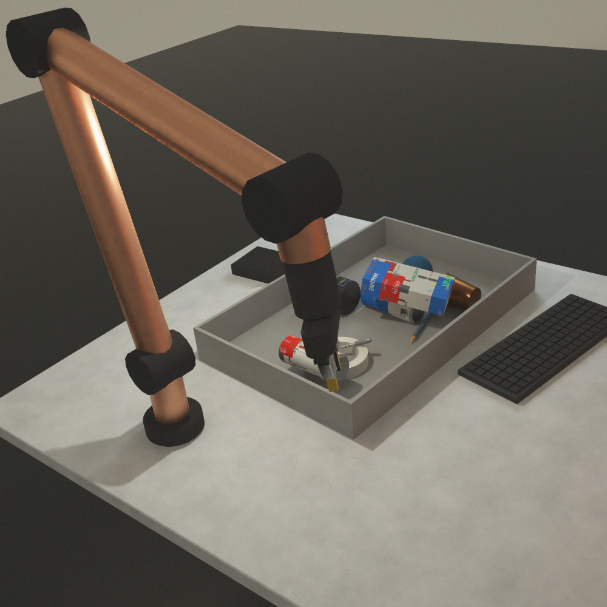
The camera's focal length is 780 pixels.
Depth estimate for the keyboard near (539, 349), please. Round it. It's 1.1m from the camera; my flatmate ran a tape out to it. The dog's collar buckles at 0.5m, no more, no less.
The keyboard near (539, 349) is at a depth of 1.1m.

